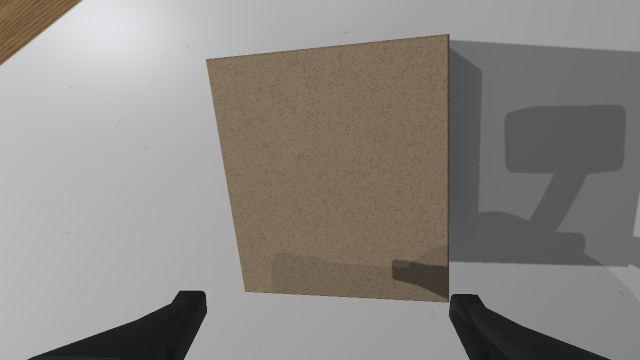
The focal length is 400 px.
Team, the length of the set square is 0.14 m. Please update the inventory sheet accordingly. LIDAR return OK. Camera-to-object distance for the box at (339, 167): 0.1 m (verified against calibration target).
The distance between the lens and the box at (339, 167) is 0.1 m.
